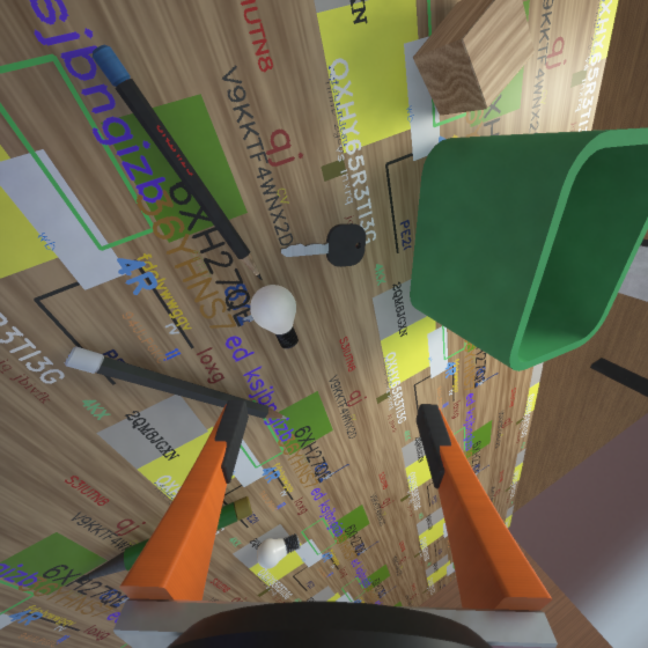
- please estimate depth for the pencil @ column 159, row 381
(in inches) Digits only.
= 7
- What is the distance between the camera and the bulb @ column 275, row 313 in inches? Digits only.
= 6
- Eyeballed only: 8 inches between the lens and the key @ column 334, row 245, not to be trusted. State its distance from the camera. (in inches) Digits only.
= 7
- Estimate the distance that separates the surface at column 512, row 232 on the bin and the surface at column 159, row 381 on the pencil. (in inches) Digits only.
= 8
